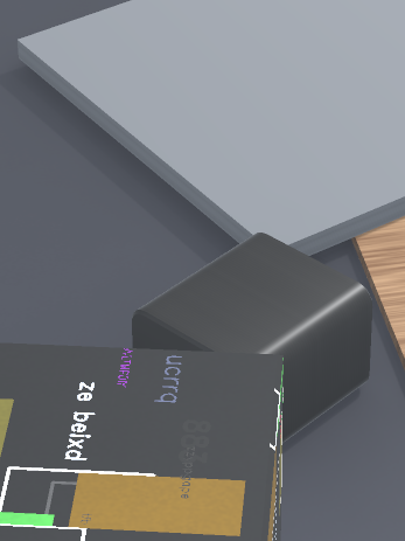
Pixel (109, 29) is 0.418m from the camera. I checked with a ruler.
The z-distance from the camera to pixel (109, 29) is 0.418m.
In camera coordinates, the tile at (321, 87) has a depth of 0.4m.
